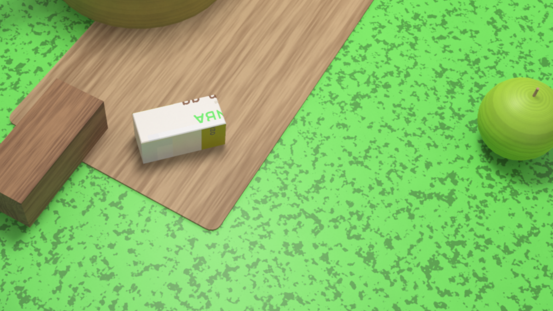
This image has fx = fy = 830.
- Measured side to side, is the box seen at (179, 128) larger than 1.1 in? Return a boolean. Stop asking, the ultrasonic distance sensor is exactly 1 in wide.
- True
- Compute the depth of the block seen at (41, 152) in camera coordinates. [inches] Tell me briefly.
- Measured from the camera, the block seen at (41, 152) is 27 in away.
